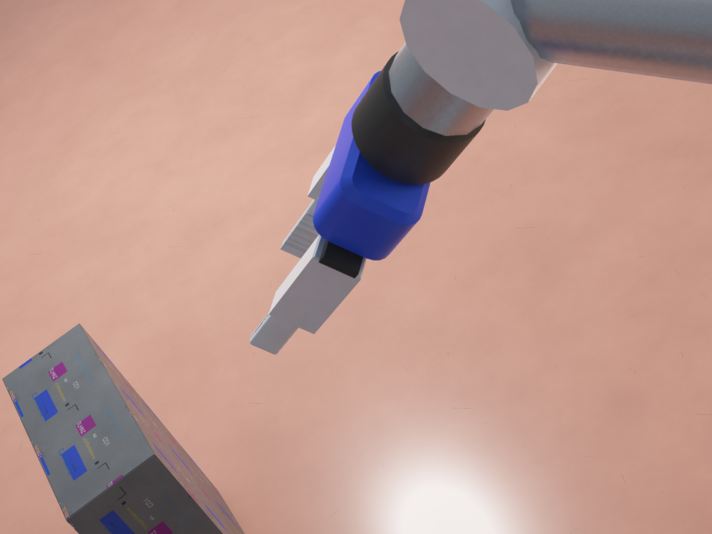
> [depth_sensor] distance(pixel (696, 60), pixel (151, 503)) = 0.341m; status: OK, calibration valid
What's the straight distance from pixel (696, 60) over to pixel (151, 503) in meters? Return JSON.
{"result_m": 0.341}
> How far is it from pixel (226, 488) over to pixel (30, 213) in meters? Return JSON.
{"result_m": 0.386}
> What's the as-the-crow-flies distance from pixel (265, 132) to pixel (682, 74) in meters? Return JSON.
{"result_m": 0.666}
